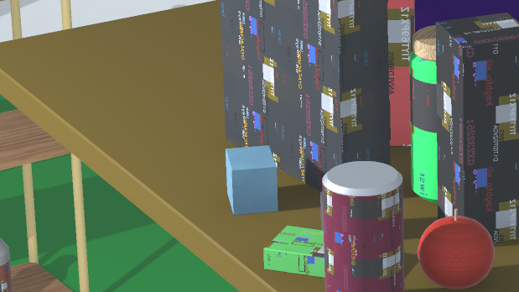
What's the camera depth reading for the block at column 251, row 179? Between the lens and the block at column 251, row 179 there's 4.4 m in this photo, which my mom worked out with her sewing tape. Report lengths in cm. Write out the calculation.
Depth ≈ 440.0 cm (as stated)
So the depth is 440.0 cm.
